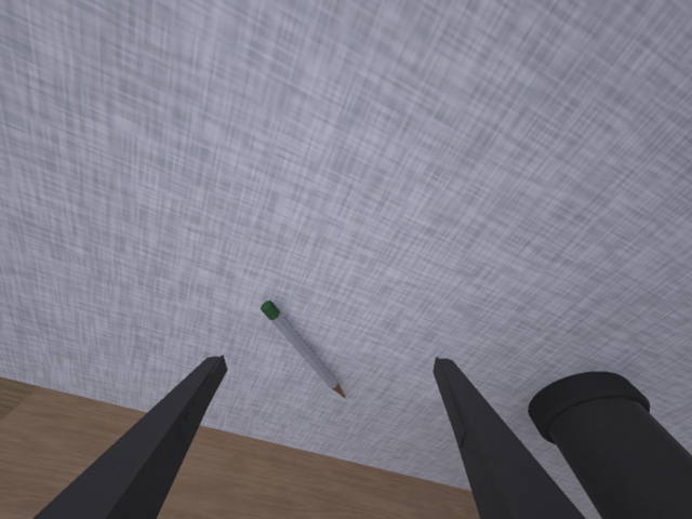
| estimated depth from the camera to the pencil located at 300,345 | 203 mm |
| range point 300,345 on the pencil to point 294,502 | 551 mm |
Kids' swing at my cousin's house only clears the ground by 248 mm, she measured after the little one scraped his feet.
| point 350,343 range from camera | 213 mm |
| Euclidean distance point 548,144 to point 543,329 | 142 mm |
